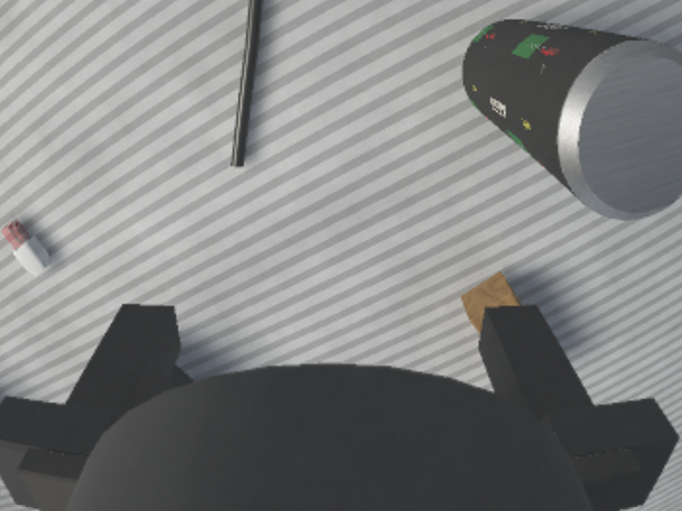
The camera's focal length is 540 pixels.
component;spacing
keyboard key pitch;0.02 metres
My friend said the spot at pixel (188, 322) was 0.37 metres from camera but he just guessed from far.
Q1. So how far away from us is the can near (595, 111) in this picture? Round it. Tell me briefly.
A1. The depth at the can near (595, 111) is 0.13 metres.

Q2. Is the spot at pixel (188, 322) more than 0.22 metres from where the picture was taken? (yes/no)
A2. Yes

